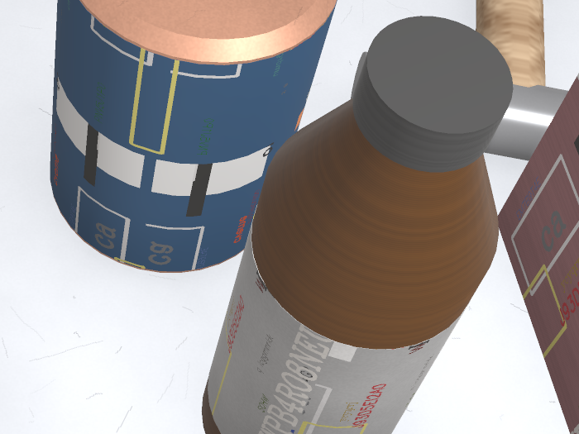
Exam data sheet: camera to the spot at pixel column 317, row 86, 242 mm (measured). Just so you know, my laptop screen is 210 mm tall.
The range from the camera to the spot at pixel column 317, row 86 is 242 mm.
